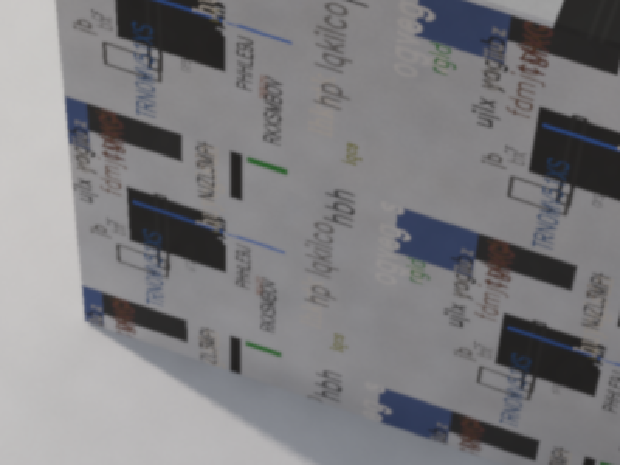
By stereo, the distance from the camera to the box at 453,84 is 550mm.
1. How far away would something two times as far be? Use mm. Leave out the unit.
1100
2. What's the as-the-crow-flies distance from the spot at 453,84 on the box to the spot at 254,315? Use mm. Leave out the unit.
122
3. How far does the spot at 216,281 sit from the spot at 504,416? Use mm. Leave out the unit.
67
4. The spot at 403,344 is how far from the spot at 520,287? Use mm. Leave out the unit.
46
